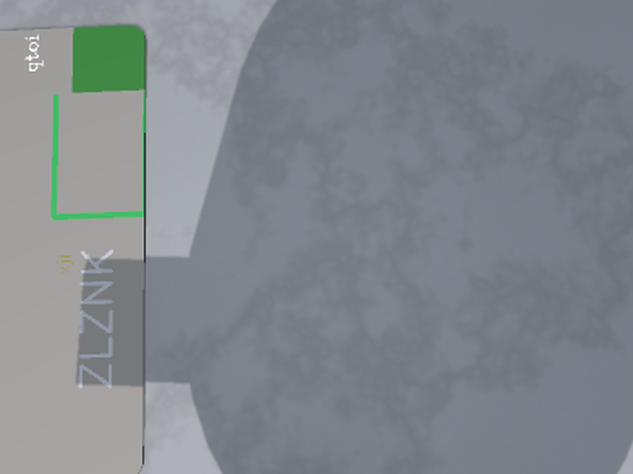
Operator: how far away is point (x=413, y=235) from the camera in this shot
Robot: I'd estimate 115 mm.
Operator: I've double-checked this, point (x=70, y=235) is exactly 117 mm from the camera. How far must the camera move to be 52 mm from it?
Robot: Going by the figure you gave, it's 65 mm.
